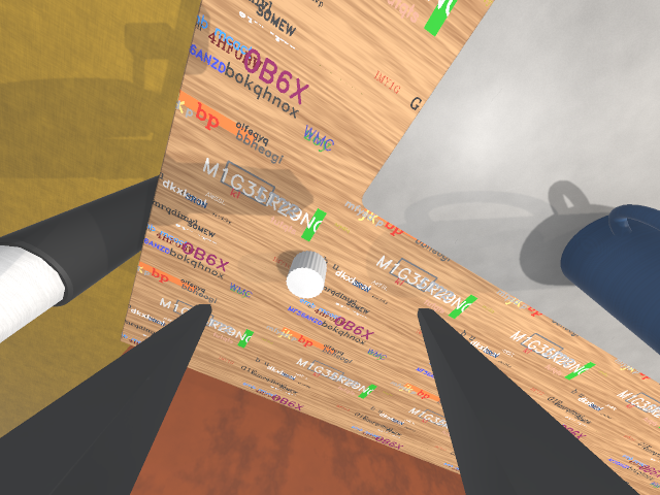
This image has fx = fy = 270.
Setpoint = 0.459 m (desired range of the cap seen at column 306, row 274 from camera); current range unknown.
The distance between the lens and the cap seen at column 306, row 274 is 0.245 m.
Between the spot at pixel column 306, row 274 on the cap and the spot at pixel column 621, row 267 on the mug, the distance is 0.243 m.
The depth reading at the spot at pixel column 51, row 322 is 1.316 m.
